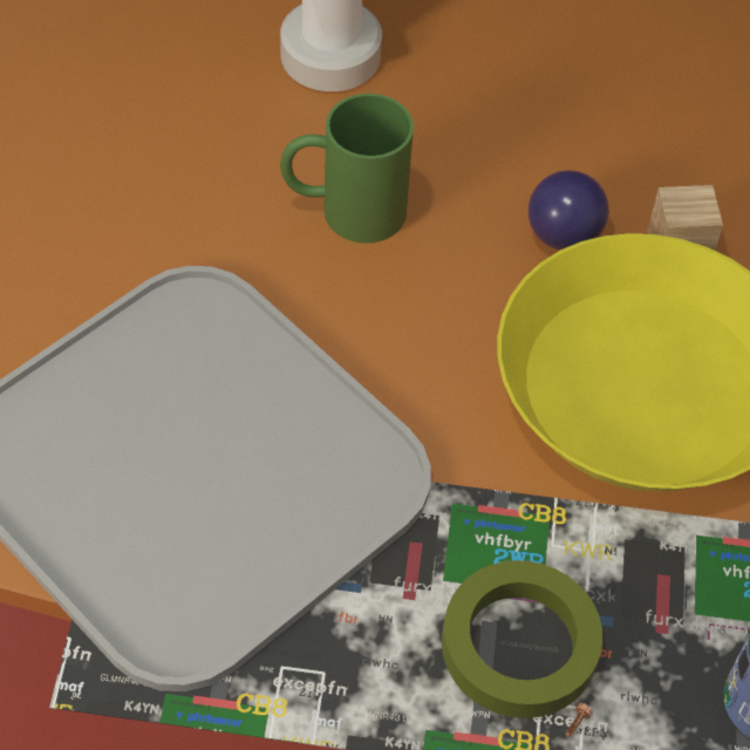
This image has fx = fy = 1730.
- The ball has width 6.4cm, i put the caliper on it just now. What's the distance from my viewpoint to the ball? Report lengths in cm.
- about 137.5cm
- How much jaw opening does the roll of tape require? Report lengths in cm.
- about 10.9cm
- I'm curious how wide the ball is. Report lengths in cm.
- 6.4cm
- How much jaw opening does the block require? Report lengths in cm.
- about 5.5cm
